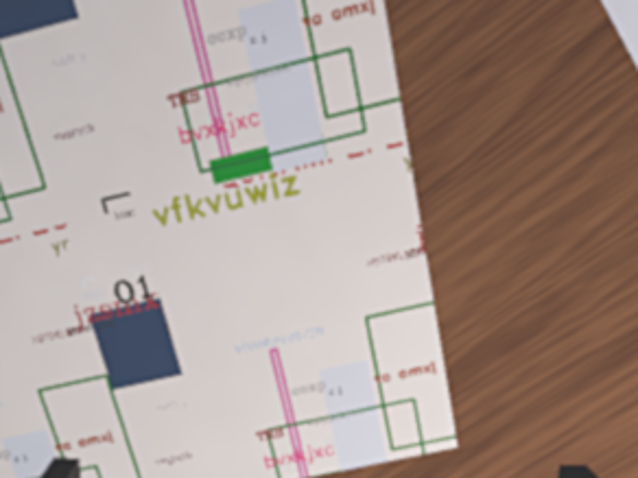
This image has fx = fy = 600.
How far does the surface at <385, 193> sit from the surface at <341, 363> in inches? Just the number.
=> 2.5
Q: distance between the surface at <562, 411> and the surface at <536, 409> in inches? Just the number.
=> 0.4
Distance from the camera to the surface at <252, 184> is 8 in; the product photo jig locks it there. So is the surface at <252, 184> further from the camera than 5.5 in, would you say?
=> Yes.
